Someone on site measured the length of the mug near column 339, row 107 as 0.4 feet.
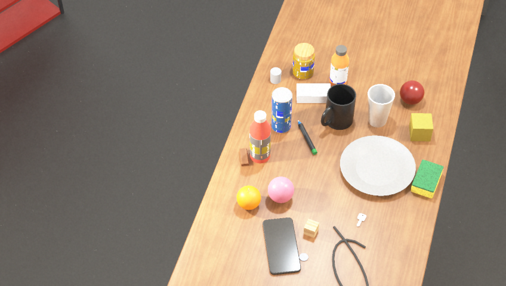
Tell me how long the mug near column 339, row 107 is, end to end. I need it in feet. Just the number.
0.4

